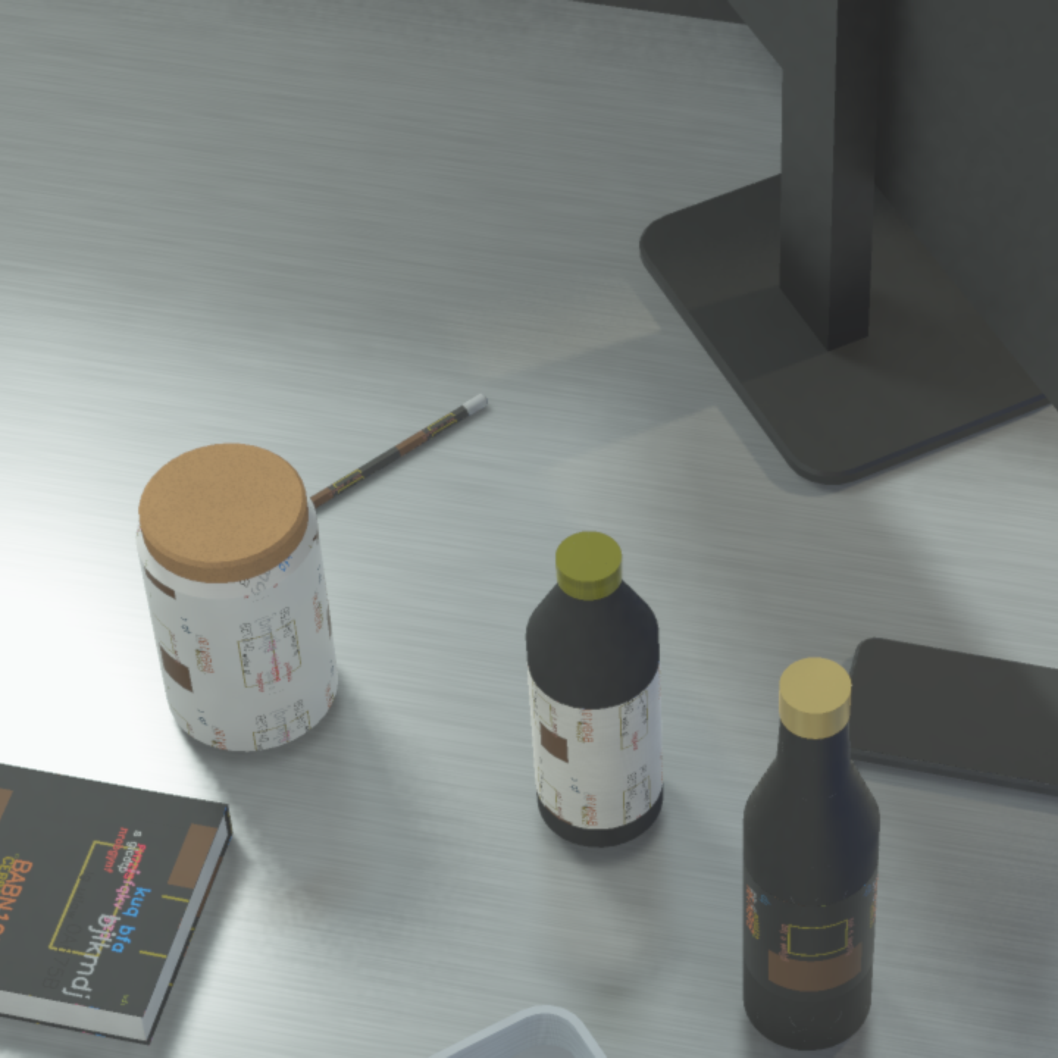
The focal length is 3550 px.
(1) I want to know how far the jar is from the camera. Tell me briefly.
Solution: Maybe 5.4 ft.
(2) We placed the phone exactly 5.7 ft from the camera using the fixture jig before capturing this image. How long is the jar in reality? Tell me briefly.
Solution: 0.5 ft end to end.
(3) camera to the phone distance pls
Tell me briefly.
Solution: 5.7 ft, as you mentioned.
